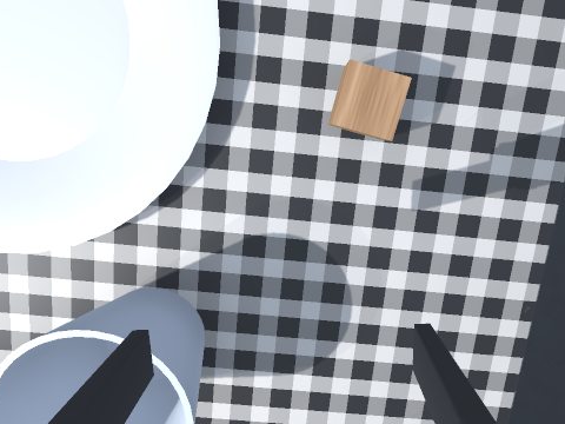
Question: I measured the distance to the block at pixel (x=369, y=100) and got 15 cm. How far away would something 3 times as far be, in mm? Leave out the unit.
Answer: 450

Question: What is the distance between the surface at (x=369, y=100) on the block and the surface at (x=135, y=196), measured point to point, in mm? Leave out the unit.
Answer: 103

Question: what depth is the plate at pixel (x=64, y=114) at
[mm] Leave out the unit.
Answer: 178

